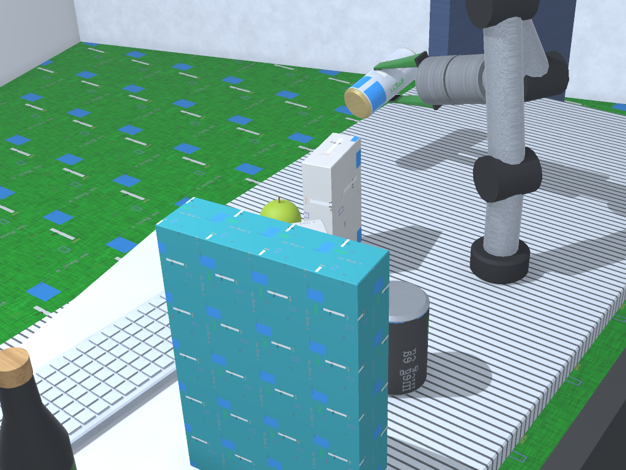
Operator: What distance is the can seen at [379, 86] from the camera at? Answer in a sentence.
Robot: The depth at the can seen at [379, 86] is 1355 mm.
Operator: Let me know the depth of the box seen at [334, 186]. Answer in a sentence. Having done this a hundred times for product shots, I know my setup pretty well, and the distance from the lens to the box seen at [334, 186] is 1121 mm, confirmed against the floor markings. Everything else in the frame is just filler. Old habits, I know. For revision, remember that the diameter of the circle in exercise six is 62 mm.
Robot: In camera coordinates, the box seen at [334, 186] has a depth of 1121 mm.
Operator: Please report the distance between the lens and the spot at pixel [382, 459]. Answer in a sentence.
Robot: In camera coordinates, the spot at pixel [382, 459] has a depth of 828 mm.
